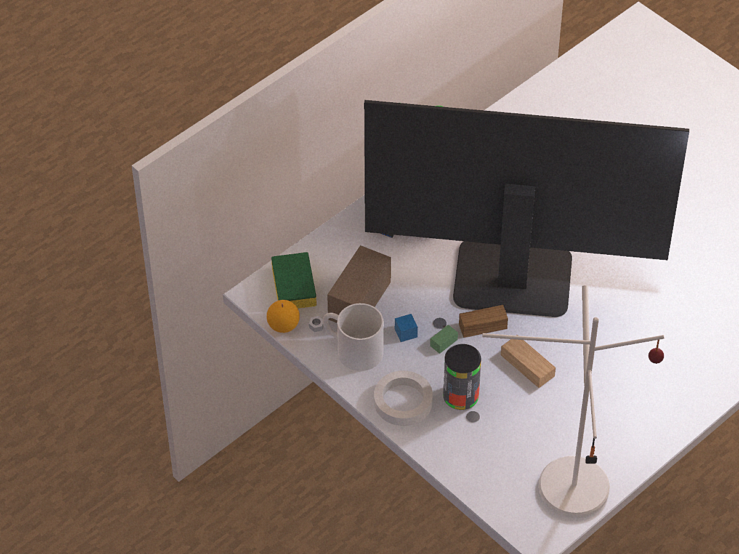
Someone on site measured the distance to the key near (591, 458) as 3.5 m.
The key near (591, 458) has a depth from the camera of 3.5 m.
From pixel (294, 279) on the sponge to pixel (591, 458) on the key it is 0.84 m.
